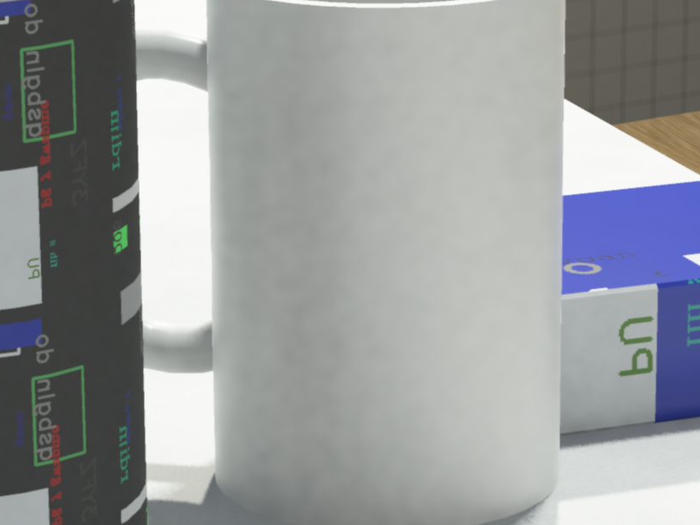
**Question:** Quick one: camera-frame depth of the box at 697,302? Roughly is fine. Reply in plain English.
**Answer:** 65 cm.

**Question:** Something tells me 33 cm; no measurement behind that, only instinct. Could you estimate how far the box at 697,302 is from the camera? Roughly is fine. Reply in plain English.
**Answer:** Depth: 65 cm.

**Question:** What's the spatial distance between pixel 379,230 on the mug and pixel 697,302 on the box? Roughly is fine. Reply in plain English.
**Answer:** Approximately 10 cm.

